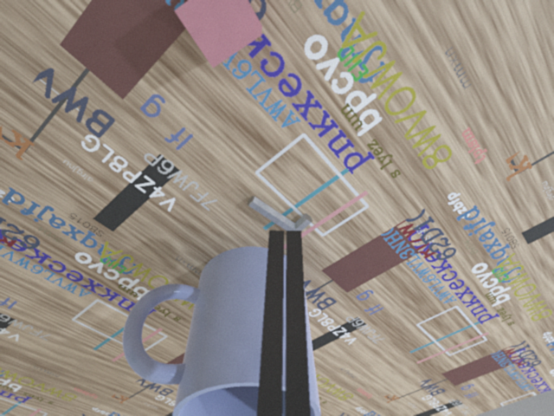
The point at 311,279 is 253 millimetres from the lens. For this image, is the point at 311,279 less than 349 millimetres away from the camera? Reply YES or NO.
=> YES
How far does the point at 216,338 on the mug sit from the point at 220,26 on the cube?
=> 147 millimetres
